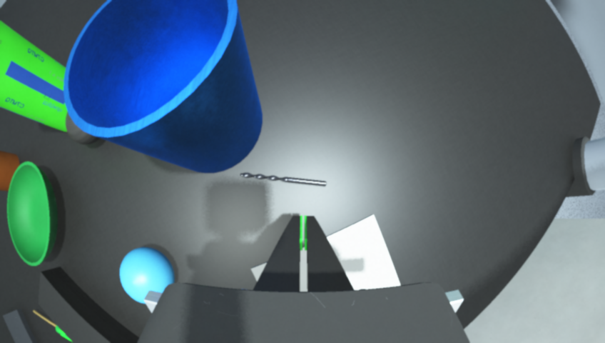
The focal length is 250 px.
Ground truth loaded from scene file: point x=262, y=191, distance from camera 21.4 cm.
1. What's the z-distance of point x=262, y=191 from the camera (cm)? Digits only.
21.4
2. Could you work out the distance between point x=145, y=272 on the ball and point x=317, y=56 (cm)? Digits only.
25.3
